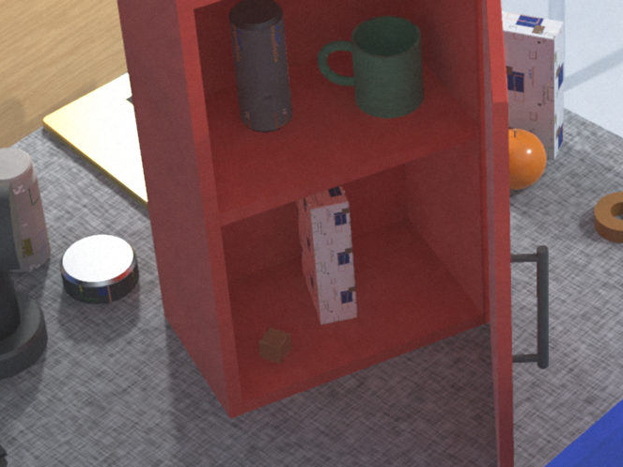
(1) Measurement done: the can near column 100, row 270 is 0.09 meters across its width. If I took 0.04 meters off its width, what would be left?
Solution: 0.05 meters
